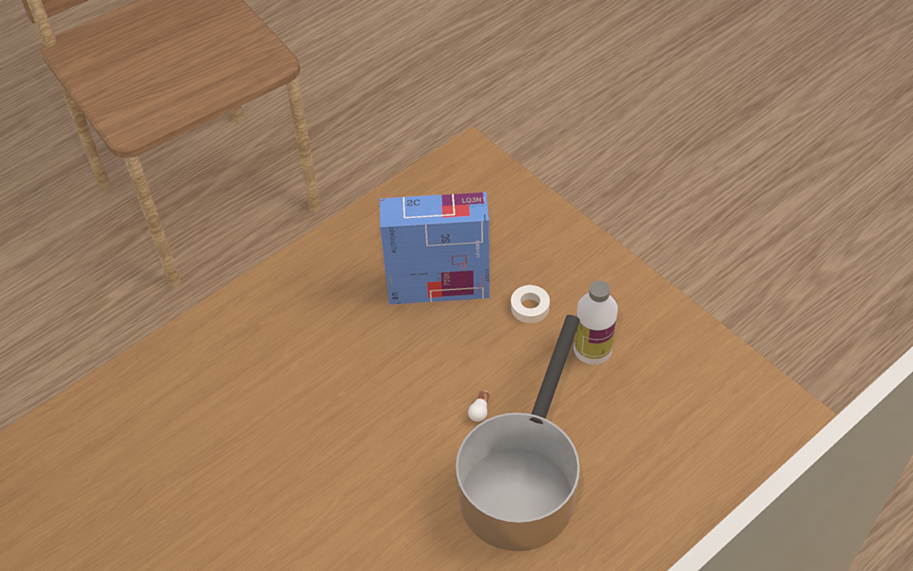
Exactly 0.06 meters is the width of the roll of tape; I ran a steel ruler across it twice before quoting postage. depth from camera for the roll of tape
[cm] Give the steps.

Physical size ≈ 6.0 cm (as stated)
Edge pixels: (511, 304), (548, 304)
Size in the image = 548 - 511 = 37 px
Focal length ≈ 1200 px
Depth = focal length * physical size / size in the image = 1200 * 6.0 / 37 = 194.6 cm
